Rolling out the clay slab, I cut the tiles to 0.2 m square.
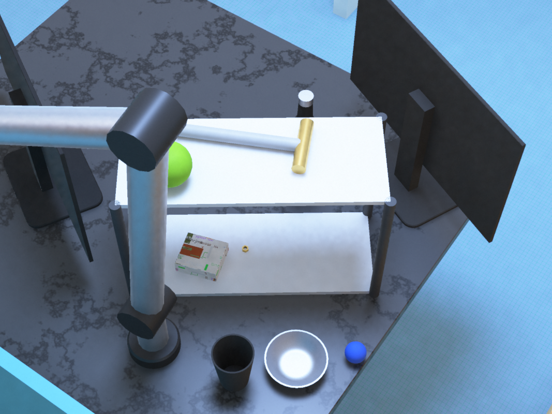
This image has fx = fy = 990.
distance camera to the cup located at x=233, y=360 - 1.9 m.
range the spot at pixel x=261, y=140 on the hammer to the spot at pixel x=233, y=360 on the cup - 0.4 m.
